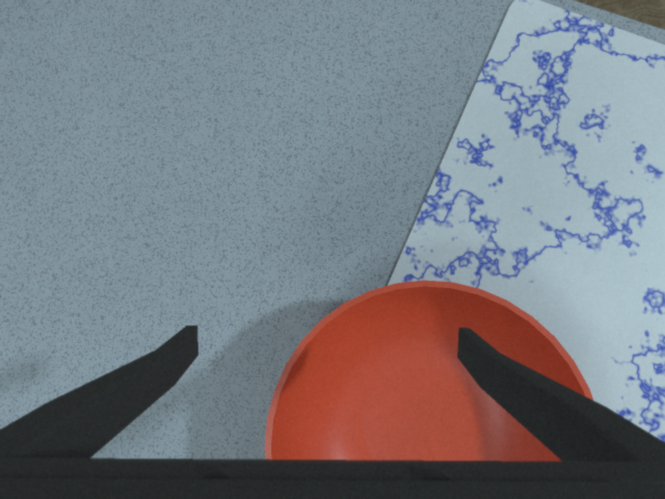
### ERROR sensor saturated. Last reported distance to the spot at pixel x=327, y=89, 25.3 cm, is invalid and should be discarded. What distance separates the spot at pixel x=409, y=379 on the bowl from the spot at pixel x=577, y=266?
11.5 cm

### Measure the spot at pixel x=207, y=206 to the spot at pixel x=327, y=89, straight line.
10.4 cm

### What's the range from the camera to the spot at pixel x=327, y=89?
28 cm

